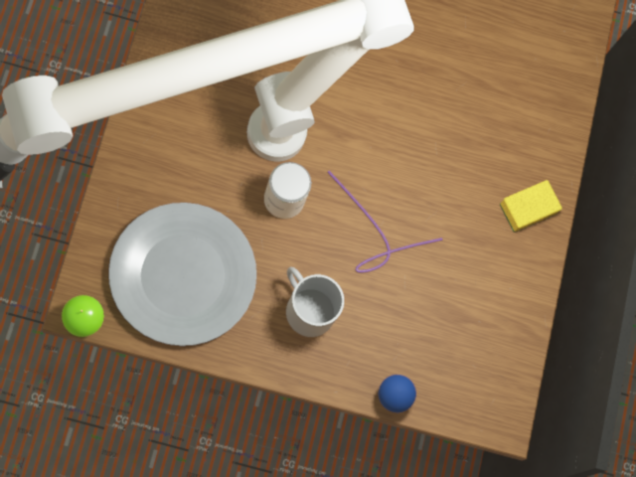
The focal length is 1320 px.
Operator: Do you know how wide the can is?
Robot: 0.2 ft
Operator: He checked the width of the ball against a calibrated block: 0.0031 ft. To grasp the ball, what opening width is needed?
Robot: Roughly 0.2 ft. The 0.0031 ft figure must have the wrong number or unit.
